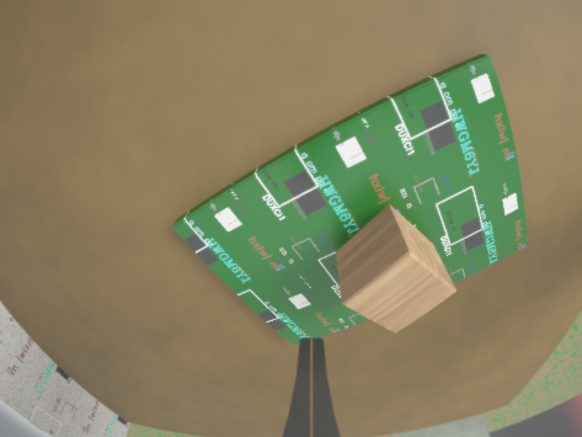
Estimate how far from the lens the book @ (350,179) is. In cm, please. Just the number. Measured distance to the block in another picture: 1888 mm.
15.1
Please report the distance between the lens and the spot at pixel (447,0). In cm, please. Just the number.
10.4
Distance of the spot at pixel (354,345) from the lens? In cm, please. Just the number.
24.6
